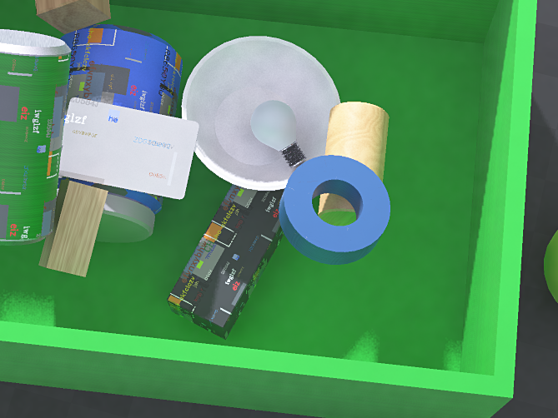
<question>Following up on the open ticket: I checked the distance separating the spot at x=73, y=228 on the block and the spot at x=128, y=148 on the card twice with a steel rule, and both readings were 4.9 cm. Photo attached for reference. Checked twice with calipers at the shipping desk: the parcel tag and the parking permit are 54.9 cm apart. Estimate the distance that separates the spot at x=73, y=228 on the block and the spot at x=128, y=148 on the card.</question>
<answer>4.9 cm</answer>
